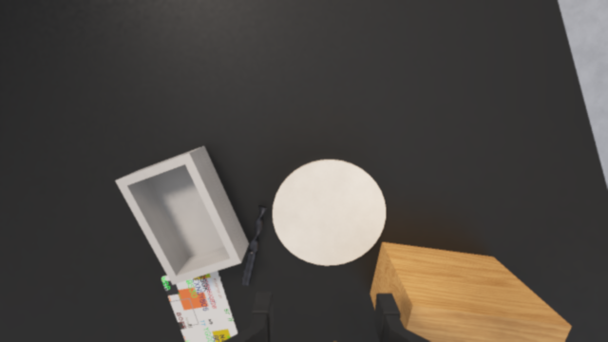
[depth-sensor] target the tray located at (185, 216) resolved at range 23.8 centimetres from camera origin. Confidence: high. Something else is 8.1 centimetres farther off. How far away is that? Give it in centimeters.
31.9 centimetres
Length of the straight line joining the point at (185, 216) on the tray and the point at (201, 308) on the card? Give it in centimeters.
approximately 9.3 centimetres
